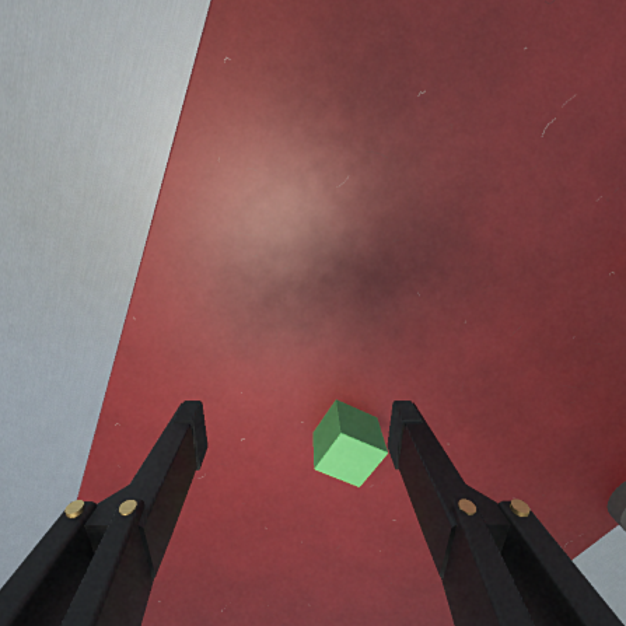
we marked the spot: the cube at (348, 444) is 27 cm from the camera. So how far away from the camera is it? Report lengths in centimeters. 27 cm.
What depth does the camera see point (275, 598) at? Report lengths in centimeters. Around 43 cm.
